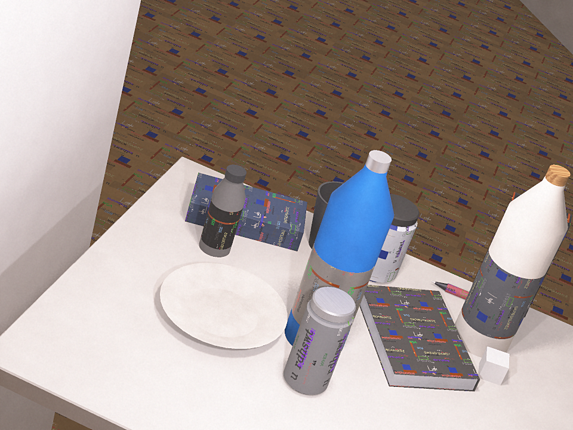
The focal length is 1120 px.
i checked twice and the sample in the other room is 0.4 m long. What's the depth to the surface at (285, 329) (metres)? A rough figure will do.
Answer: 1.6 m
